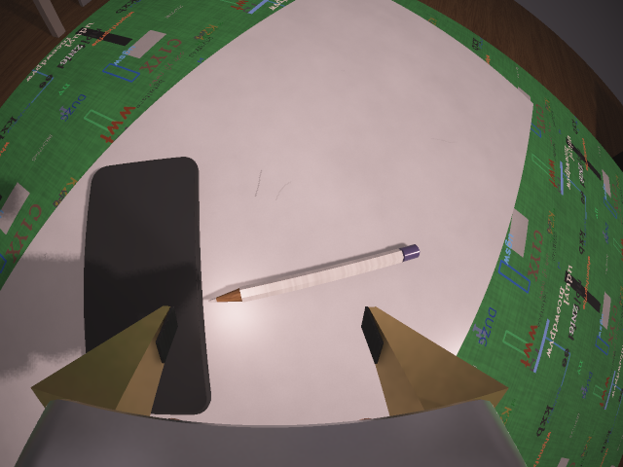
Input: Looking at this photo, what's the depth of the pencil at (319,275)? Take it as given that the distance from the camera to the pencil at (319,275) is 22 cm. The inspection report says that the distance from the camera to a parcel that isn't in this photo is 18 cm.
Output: 22 cm from the camera.
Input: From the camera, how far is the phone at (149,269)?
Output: 19.9 cm from the camera.
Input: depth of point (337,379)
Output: The depth is 21.2 cm.
